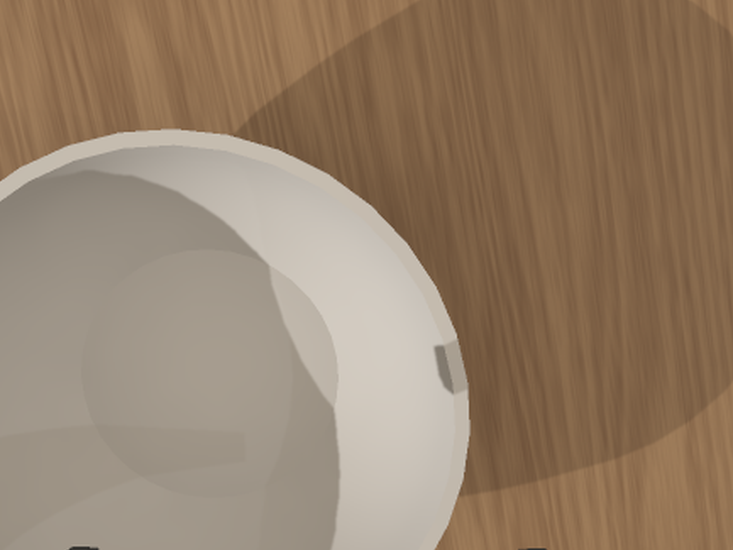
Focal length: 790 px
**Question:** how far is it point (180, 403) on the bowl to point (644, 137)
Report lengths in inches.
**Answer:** Approximately 5.2 inches.

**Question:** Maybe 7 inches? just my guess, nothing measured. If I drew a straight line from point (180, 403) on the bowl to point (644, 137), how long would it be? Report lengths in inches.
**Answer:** It comes to 5.2 inches.

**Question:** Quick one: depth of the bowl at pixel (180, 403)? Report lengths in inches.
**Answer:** Estimated at 7.8 inches.

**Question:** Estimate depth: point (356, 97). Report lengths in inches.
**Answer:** It's about 7.5 inches away.

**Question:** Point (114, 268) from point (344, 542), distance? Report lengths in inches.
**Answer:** Roughly 3.4 inches.

